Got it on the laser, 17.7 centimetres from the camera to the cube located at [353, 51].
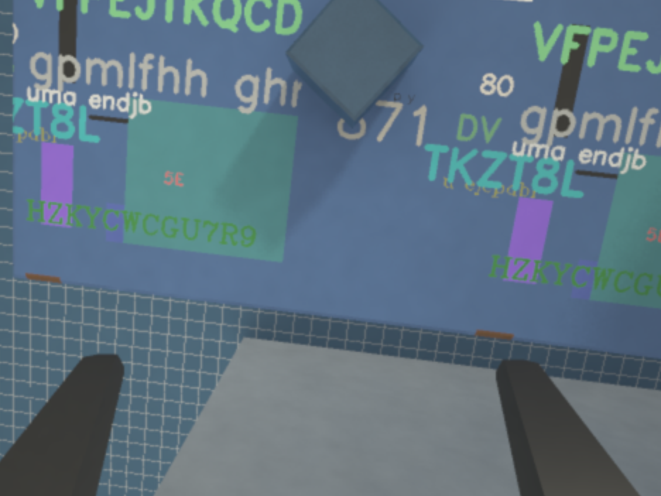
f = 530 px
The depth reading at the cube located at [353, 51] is 17.7 centimetres.
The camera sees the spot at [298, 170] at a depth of 21.4 centimetres.
